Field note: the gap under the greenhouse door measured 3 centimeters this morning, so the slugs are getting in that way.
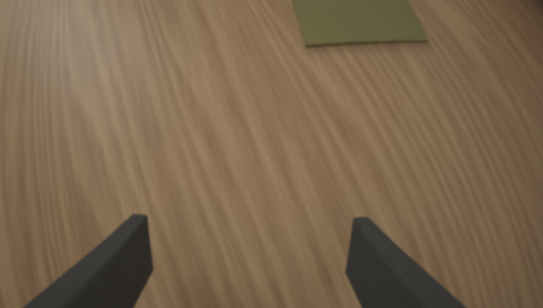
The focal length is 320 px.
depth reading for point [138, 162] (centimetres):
13
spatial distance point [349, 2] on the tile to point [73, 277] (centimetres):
18
